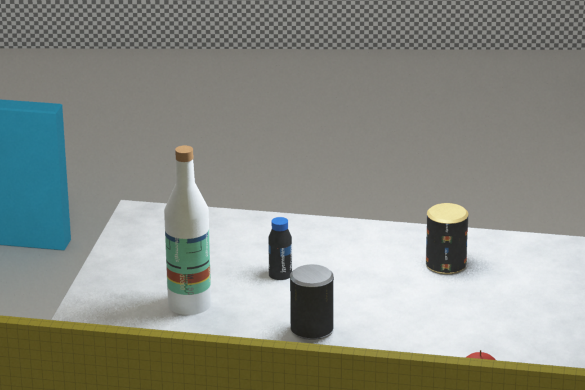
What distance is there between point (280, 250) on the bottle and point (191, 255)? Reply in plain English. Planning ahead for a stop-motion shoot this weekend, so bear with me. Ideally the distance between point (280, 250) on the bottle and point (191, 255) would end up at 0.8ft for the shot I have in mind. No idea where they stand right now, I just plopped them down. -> Around 0.7ft.
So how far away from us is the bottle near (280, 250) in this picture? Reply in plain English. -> Depth: 11.6ft.
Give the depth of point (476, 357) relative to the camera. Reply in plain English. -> 10.6ft or so.
